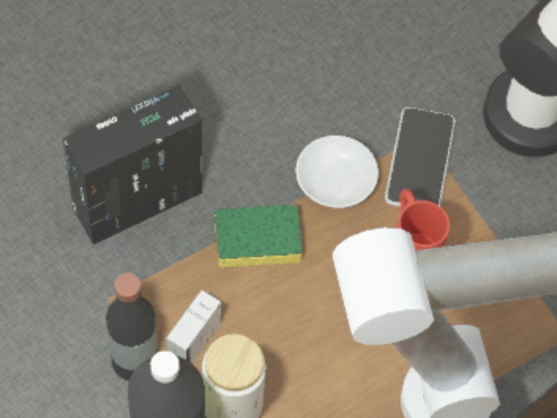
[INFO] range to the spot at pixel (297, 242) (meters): 2.24
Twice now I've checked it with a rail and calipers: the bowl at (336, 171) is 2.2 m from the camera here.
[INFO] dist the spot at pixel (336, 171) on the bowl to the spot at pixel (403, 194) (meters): 0.12
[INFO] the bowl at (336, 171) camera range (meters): 2.2
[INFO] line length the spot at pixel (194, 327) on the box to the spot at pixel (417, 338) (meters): 0.35
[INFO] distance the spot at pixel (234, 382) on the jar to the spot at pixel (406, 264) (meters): 0.32
